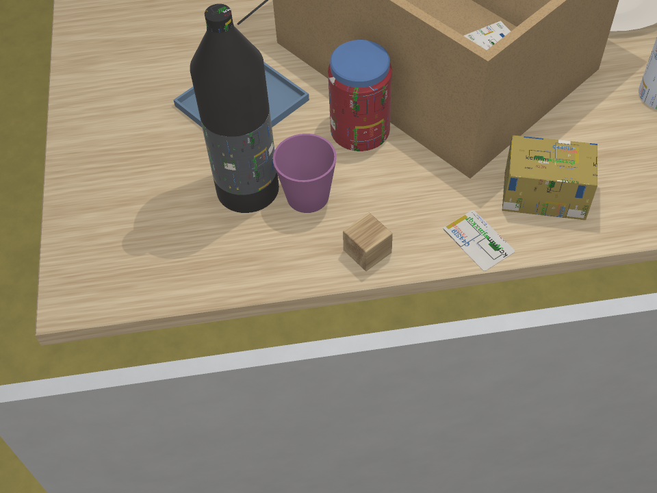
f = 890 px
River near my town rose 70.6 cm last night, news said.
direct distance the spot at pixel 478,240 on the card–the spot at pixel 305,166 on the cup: 25.7 cm.
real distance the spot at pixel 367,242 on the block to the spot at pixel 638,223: 37 cm.
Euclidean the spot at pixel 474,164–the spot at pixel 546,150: 10.2 cm.
